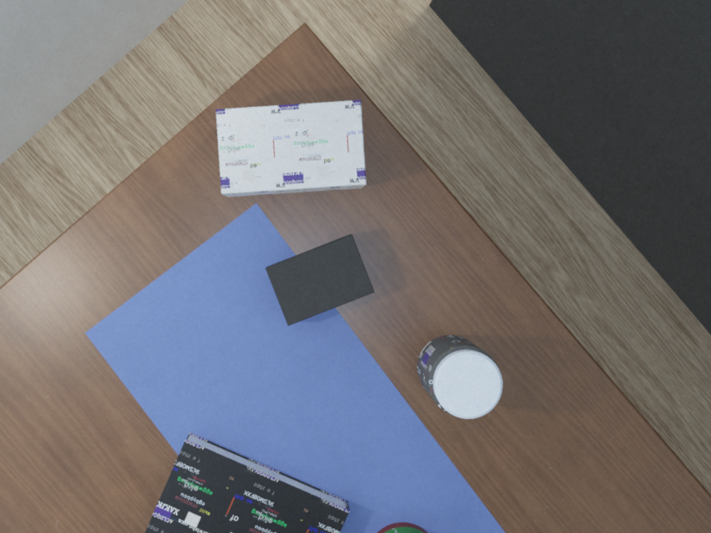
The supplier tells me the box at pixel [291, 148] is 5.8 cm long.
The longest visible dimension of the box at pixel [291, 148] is 5.8 cm.
